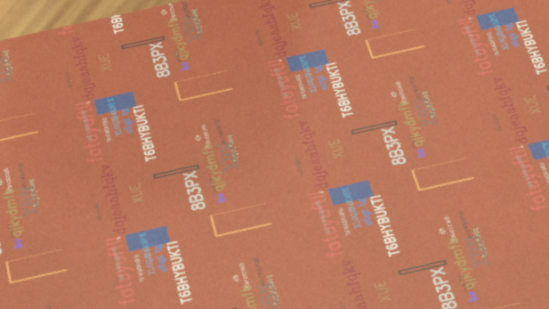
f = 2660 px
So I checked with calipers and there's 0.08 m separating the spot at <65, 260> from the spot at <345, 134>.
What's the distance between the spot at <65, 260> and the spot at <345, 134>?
0.08 m
